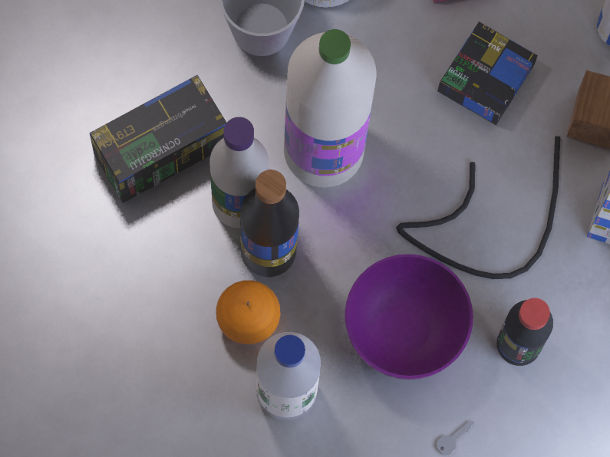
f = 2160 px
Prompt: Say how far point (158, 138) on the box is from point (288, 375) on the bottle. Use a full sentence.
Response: Between point (158, 138) on the box and point (288, 375) on the bottle, the distance is 0.32 m.

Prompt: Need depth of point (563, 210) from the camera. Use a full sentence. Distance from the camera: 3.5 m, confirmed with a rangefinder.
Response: Measured from the camera, point (563, 210) is 3.5 m away.

